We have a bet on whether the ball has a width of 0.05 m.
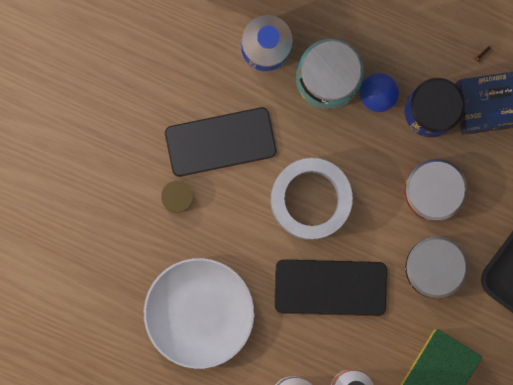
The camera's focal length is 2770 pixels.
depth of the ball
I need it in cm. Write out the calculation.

Actual size ~ 5.3 cm
Endpoints: (365, 106), (392, 79)
Size in the image = sqrt((392 - 365)**2 + (106 - 79)**2) = 38 px
Distance = focal length * actual size / size in the image = 2770 * 5.3 / 38 = 386.3 cm
